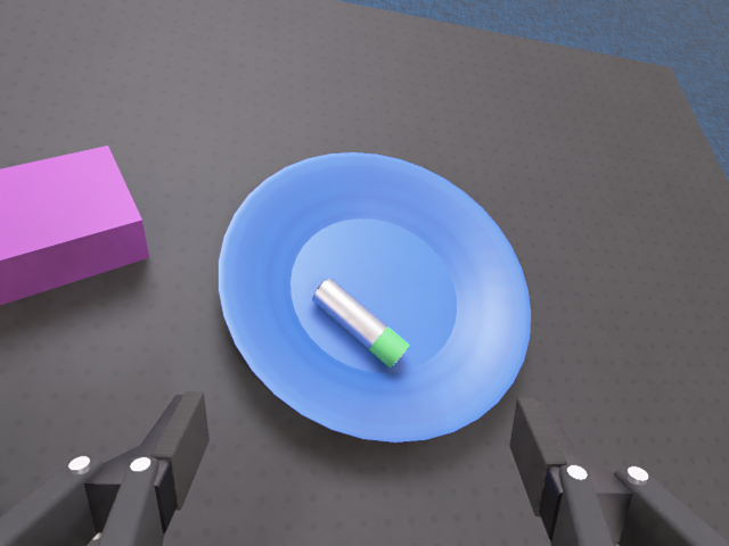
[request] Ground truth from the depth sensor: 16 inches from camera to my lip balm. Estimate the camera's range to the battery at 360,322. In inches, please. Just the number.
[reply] 9.5
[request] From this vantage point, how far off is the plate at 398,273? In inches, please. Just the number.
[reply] 10.8
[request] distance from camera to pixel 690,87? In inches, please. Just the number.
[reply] 78.9
